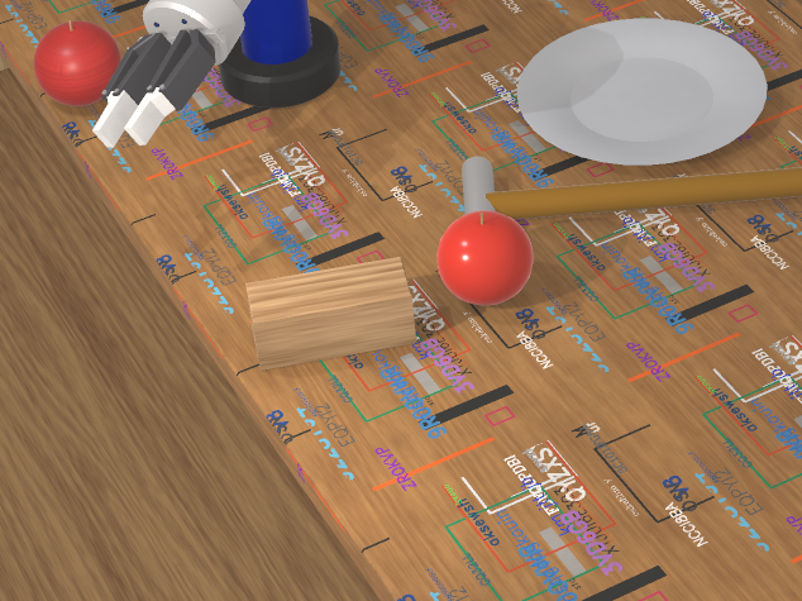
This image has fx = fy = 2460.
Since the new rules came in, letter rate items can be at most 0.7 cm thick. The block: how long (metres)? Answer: 0.13
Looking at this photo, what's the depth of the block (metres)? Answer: 1.94
